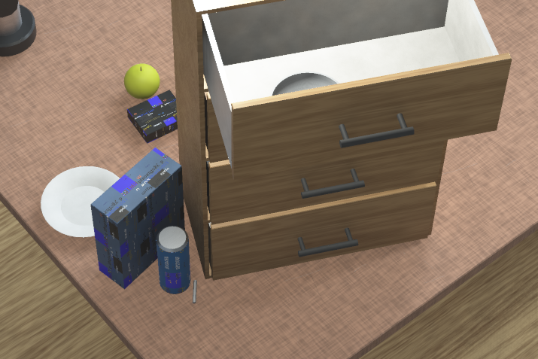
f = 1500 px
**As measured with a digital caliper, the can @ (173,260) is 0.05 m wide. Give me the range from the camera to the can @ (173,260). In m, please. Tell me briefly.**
It's 2.42 m away.

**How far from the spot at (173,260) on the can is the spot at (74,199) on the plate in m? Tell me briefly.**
It comes to 0.29 m.

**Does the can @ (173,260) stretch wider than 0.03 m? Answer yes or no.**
Yes

